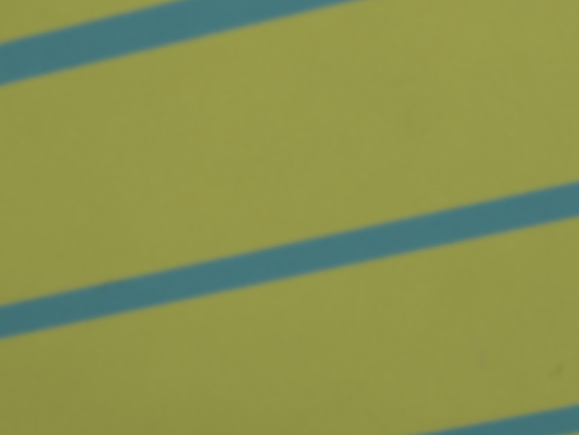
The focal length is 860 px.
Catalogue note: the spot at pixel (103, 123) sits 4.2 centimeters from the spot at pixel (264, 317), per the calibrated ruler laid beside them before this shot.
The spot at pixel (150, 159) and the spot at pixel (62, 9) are 2.6 centimeters apart.
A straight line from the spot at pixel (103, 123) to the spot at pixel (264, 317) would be 4.2 centimeters long.
